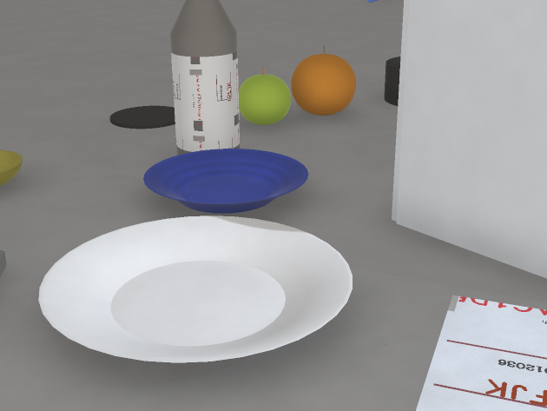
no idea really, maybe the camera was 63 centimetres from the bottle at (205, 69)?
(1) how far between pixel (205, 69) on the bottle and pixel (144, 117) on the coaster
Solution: About 21.8 centimetres
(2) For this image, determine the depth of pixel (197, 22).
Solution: About 72.1 centimetres
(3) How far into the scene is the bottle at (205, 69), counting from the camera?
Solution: About 73.1 centimetres
